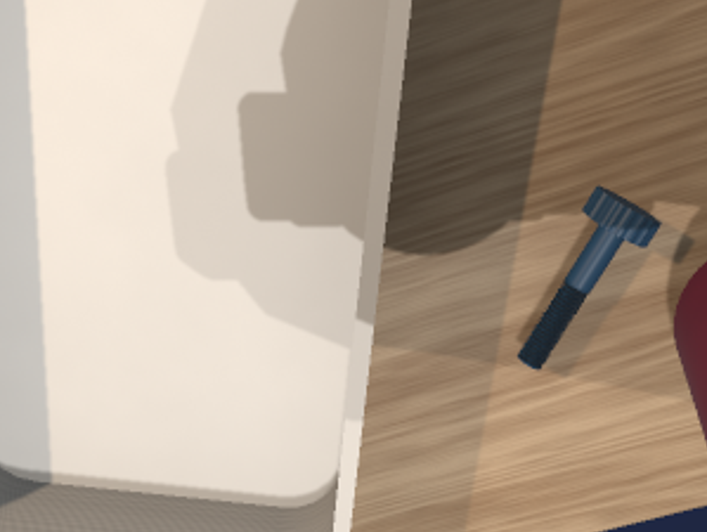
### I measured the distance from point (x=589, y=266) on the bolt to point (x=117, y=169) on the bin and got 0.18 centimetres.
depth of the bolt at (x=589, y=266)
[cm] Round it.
roughly 28 centimetres

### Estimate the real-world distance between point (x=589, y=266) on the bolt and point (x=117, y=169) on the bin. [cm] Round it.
That 0.18 centimetres doesn't fit this picture. I'd estimate 16 centimetres.

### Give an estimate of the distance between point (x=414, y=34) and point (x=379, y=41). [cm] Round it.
roughly 1 centimetre

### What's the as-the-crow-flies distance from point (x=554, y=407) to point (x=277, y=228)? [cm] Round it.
roughly 12 centimetres

